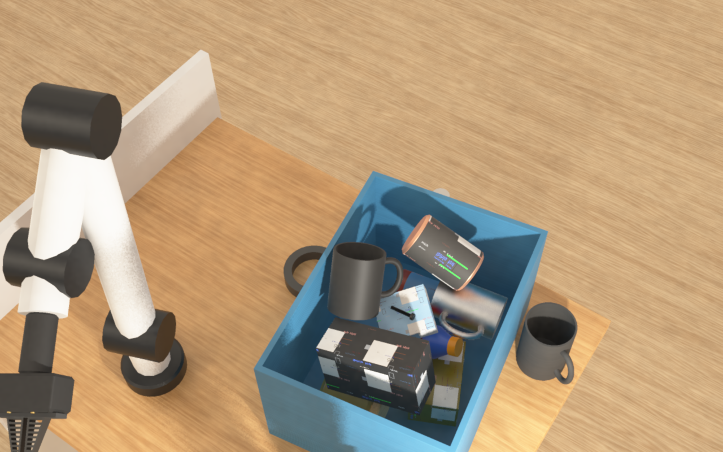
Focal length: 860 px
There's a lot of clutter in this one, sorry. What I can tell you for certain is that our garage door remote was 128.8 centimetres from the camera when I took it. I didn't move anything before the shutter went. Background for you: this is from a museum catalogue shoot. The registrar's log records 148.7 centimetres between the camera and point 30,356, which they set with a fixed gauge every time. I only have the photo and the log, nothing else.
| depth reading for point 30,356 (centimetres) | 148.7 |
